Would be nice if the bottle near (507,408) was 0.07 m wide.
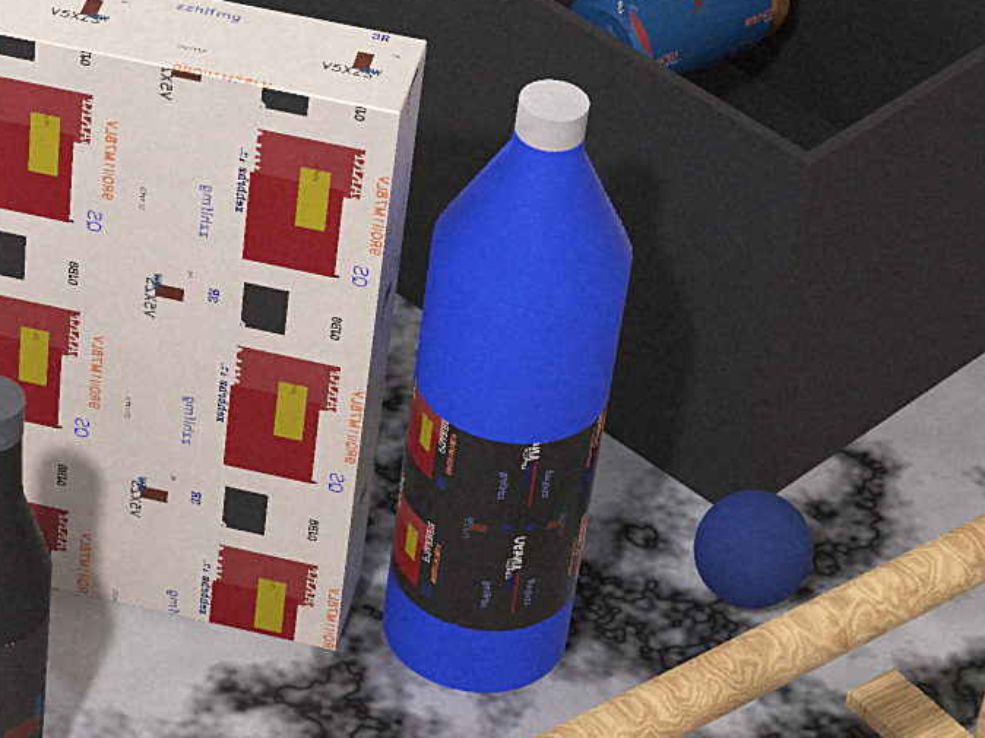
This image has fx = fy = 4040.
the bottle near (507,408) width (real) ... 0.09 m
